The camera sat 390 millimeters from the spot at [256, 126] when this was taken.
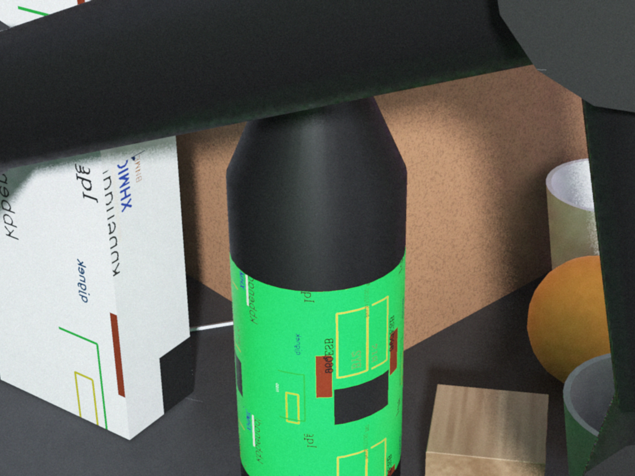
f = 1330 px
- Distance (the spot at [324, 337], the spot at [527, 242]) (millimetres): 216
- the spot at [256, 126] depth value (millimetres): 390
